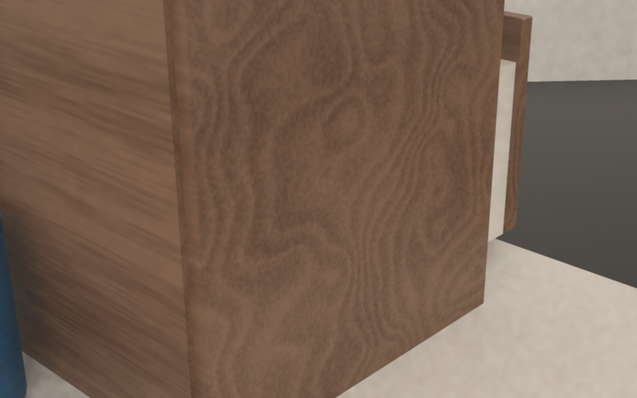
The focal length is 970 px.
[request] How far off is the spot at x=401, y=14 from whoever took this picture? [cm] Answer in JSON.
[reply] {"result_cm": 45.9}
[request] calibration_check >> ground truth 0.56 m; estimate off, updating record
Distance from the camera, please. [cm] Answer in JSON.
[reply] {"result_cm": 56}
